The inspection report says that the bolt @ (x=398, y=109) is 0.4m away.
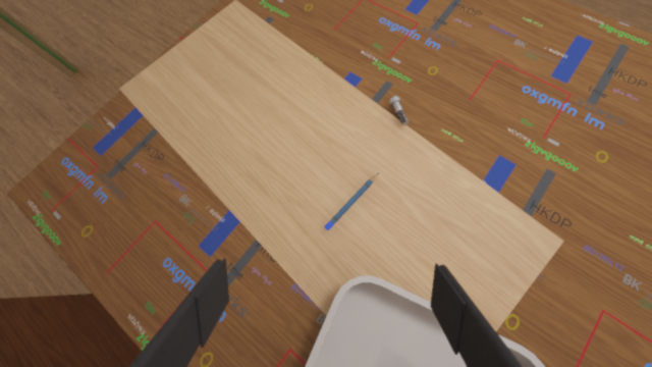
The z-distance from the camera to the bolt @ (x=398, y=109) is 0.4m.
